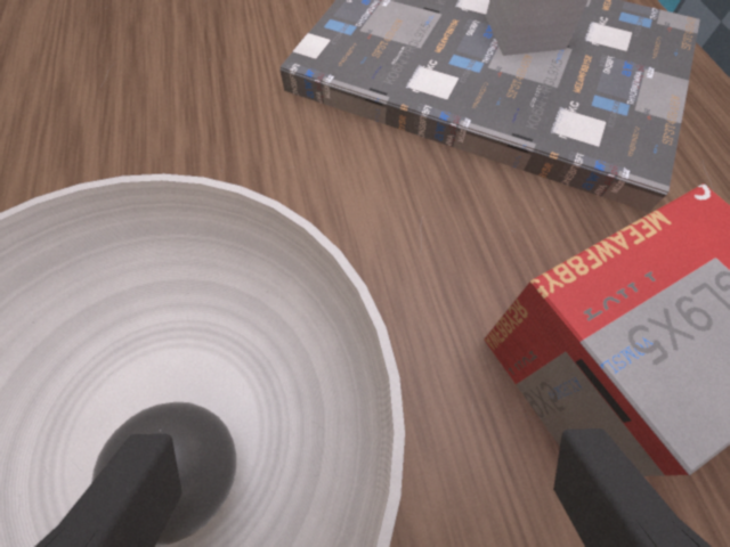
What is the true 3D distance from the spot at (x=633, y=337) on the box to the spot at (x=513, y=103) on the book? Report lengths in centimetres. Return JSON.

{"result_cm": 15.4}

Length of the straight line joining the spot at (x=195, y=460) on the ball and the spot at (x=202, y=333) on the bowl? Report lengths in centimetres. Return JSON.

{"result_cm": 6.7}

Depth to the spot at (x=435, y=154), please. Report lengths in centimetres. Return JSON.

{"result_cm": 23}

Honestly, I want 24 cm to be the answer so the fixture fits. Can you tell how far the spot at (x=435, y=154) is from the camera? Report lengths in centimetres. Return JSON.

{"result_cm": 23}

